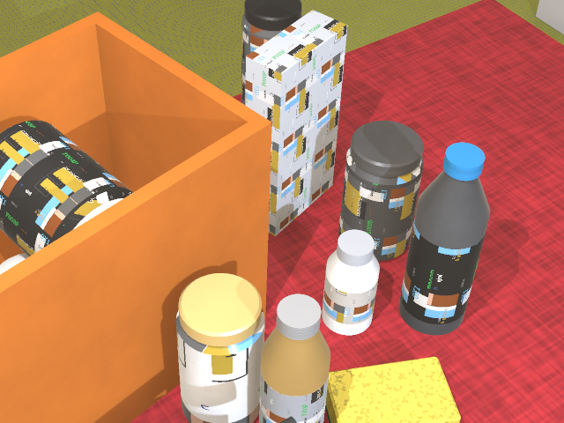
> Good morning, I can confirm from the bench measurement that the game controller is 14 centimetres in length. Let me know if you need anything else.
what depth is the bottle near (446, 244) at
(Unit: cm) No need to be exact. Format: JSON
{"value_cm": 76}
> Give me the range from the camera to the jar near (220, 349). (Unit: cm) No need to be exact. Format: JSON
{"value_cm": 68}
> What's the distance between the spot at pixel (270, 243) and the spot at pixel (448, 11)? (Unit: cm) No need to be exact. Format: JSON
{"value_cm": 187}
